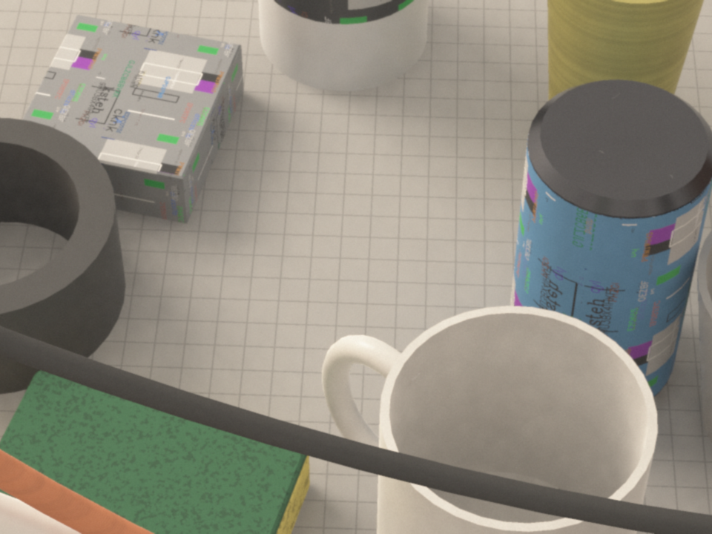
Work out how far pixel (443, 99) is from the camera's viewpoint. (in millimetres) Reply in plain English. Pixel (443, 99) has a depth from the camera of 854 millimetres.
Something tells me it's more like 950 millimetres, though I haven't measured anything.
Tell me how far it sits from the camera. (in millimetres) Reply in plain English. Pixel (443, 99) has a depth from the camera of 854 millimetres.
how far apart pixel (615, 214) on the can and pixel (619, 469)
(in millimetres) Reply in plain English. Pixel (615, 214) on the can and pixel (619, 469) are 90 millimetres apart.
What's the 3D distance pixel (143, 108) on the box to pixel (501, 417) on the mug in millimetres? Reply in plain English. Taking depth into account, pixel (143, 108) on the box and pixel (501, 417) on the mug are 217 millimetres apart.
